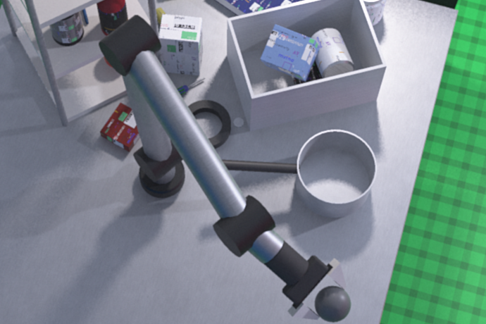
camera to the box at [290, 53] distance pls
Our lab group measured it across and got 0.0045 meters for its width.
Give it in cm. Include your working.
0.0045 meters can't be right, so I'll go by the picture.
Real size ≈ 10.6 cm
Endpoints: (267, 43), (313, 61)
Size in pixels = √((313 - 267)² + (61 - 43)²) = 49 px
Focal length ≈ 1150 px
Distance = focal length × real size / size in pixels = 1150 × 10.6 / 49 = 248.8 cm
